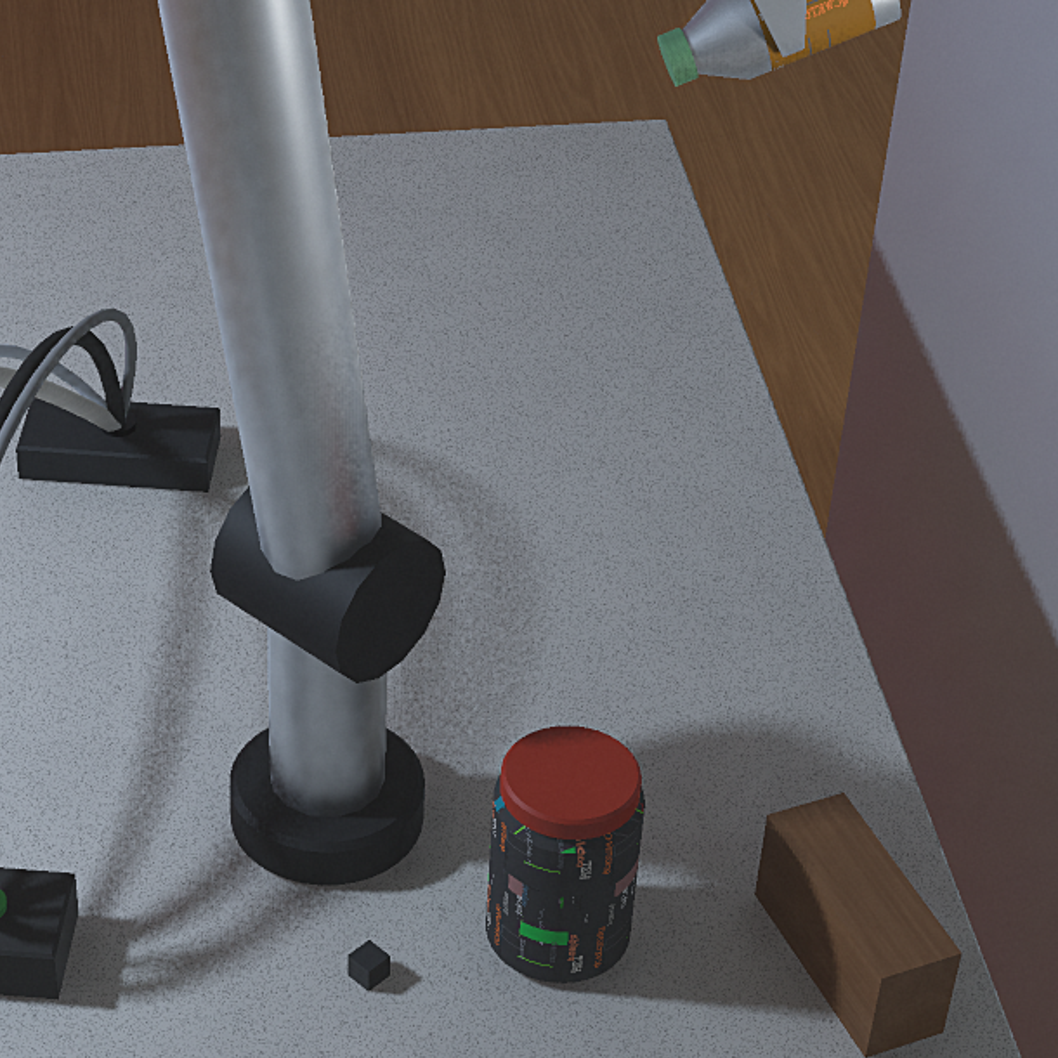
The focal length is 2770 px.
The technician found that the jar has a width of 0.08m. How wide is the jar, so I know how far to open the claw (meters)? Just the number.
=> 0.08
